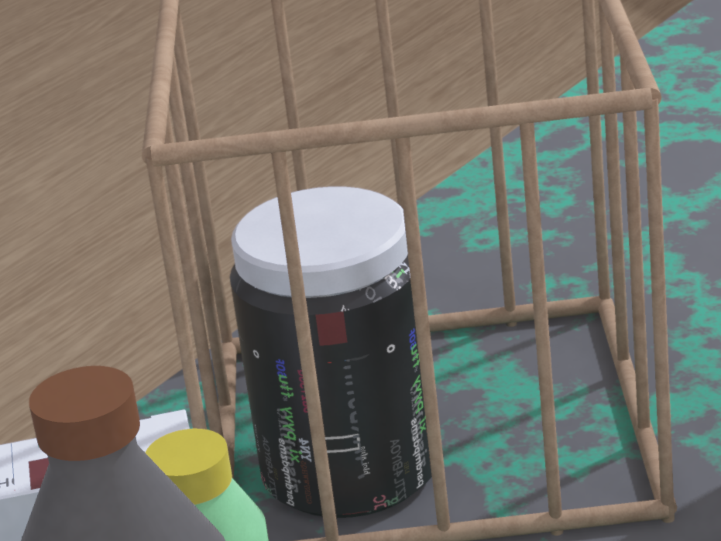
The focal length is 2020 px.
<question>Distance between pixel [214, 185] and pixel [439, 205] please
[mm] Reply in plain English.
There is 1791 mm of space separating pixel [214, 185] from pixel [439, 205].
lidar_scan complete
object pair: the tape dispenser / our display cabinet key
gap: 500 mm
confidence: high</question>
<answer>Straight line: 1791 mm.</answer>
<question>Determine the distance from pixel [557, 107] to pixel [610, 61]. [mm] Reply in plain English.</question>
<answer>I get 106 mm.</answer>
